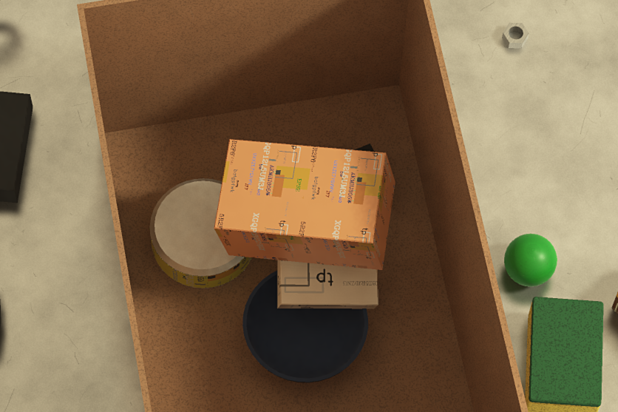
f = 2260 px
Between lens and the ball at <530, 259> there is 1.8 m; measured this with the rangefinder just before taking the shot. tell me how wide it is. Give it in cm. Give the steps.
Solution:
Depth ~ 180.0 cm (as stated)
Edge pixels: (504, 260), (557, 260)
Size in pixels = 557 - 504 = 53 px
Physical size = depth * size in pixels / focal length = 180.0 * 53 / 2260 = 4.2 cm
